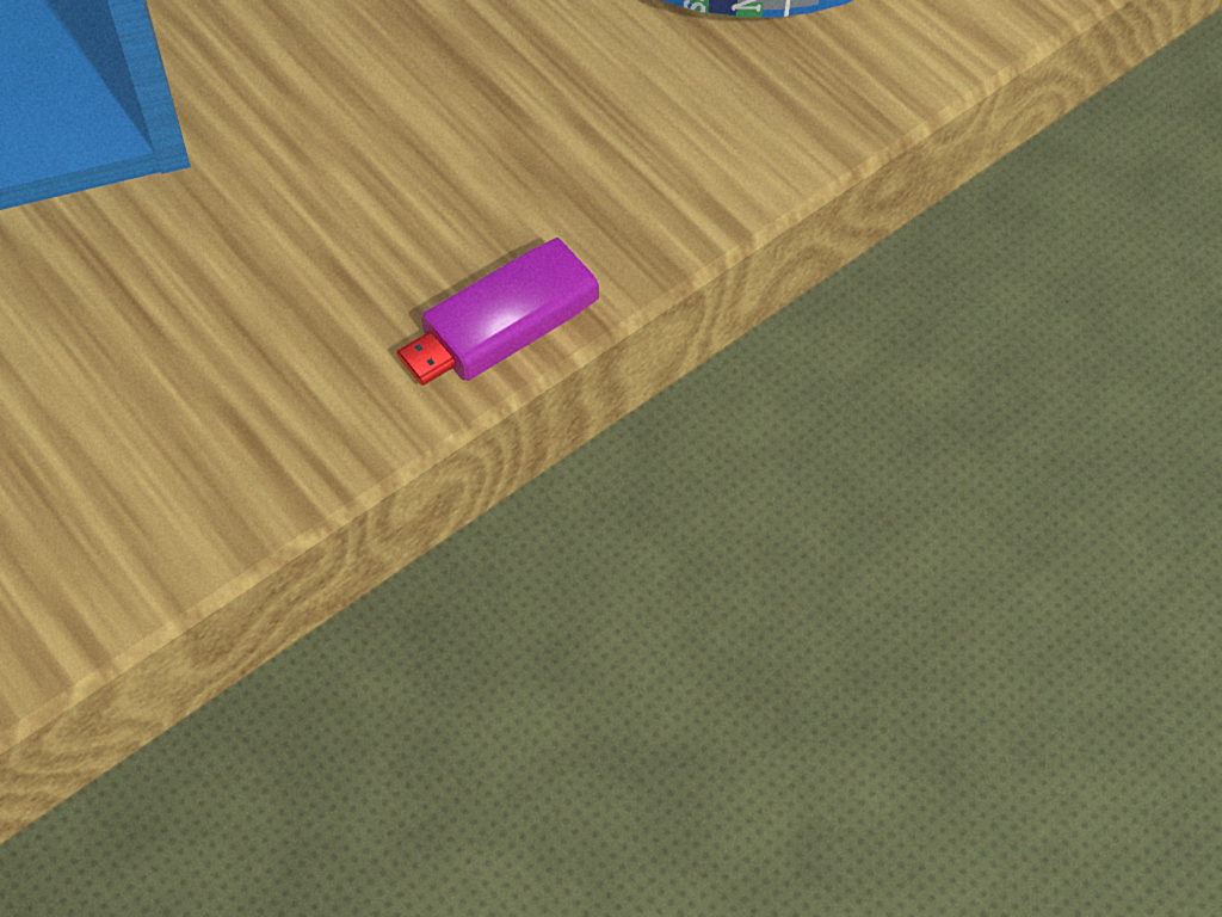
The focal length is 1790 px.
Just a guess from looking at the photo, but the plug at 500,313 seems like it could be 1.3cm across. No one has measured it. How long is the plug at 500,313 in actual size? The longest visible dimension of the plug at 500,313 is 3.6cm.
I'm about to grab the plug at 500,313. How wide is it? The span of the plug at 500,313 from edge to edge is 1.4cm.
